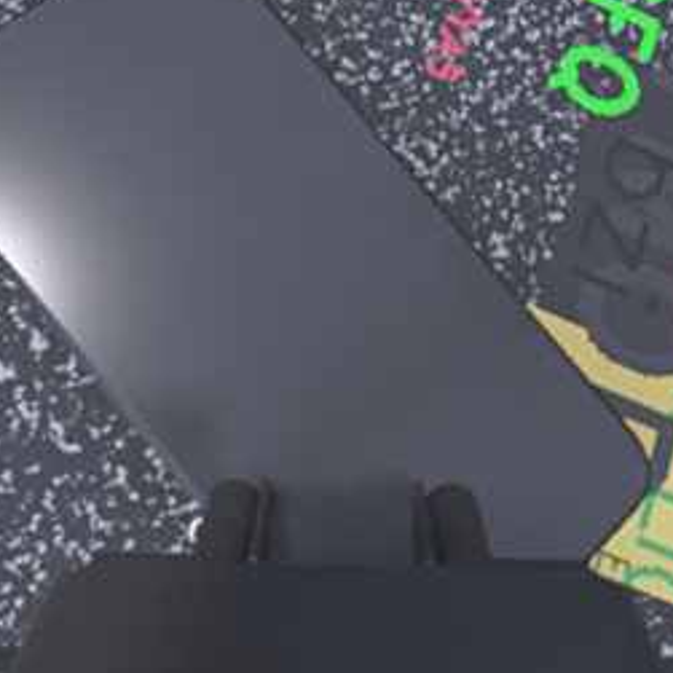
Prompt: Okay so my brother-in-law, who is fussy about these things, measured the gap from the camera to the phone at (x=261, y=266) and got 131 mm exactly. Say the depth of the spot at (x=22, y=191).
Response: 125 mm

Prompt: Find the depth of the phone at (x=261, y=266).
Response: 131 mm

